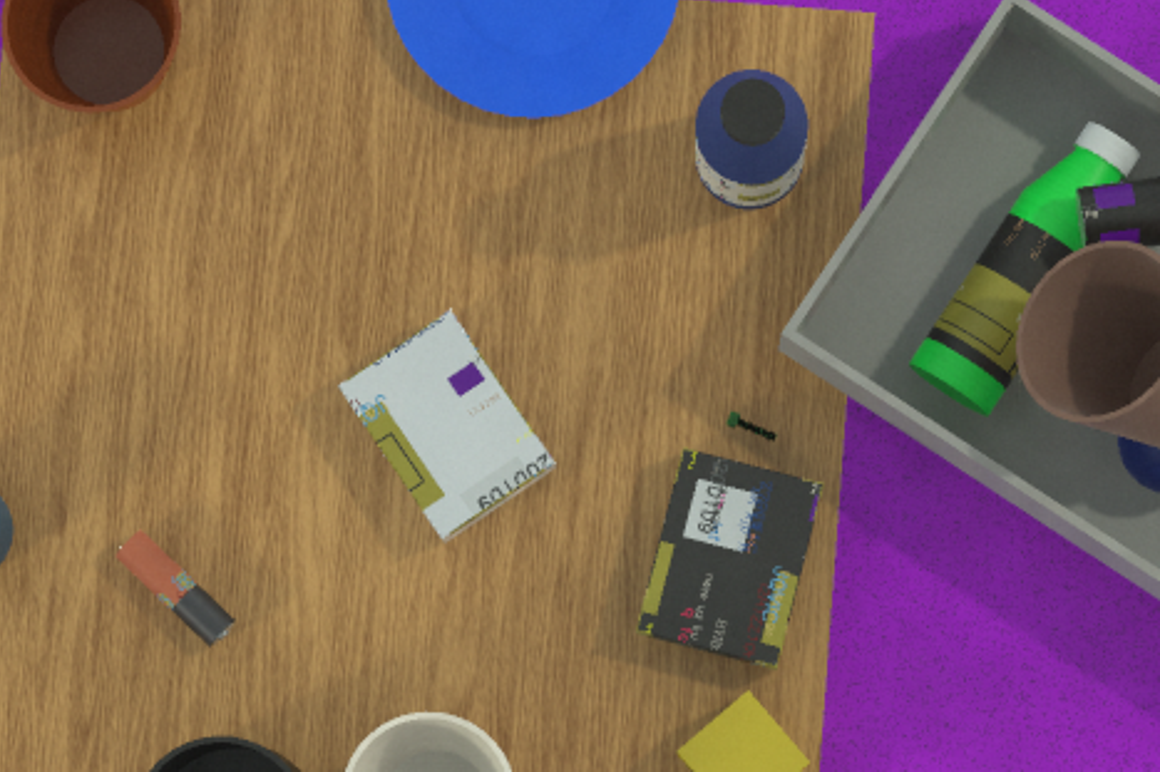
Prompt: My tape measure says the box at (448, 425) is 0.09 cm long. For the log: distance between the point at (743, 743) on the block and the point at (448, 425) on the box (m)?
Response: About 0.21 m, straight-line.

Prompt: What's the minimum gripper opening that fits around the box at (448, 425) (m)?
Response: Around 0.07 m, I'd say.

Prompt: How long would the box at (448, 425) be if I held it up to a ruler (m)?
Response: About 0.09 m, going by the photo. Is 0.09 cm a typo?

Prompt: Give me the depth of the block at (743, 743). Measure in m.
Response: Estimated at 2.61 m.

